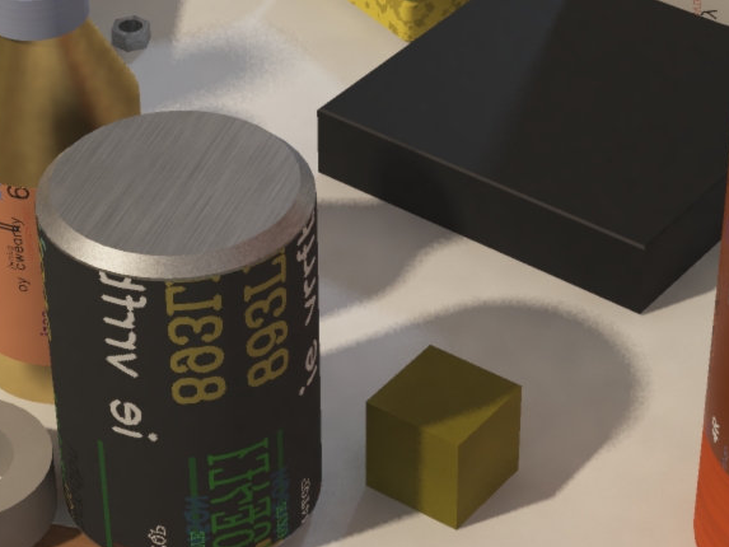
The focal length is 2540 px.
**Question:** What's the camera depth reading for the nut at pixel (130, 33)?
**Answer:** roughly 91.6 centimeters

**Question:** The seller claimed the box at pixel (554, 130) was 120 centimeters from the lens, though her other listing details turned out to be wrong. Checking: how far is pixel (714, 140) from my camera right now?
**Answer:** roughly 82.5 centimeters

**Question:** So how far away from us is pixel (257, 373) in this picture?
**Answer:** roughly 66.6 centimeters

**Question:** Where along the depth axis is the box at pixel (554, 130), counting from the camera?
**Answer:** roughly 83 centimeters

